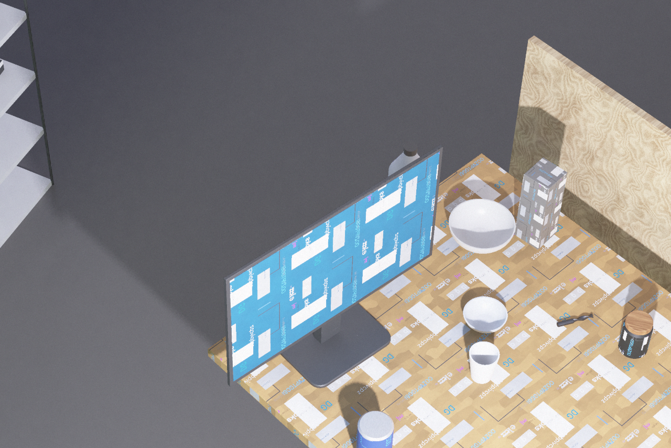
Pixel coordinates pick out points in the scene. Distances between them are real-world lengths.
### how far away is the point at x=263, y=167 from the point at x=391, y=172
4 ft

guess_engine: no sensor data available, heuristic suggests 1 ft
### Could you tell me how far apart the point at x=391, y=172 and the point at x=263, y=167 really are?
4 ft

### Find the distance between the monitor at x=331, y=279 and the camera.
12 ft

